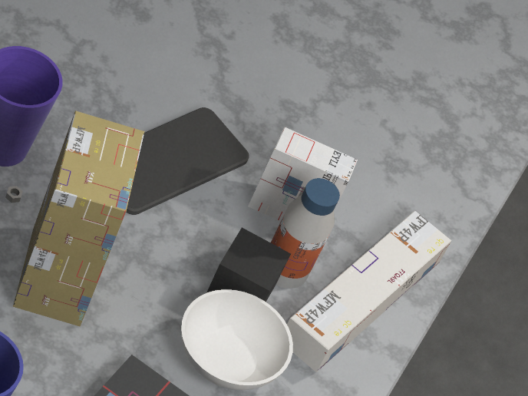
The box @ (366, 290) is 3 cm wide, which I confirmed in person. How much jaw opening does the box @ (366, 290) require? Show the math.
True size: about 3.0 cm (from the question)
No estimate is needed, so the answer is 3.0 cm.
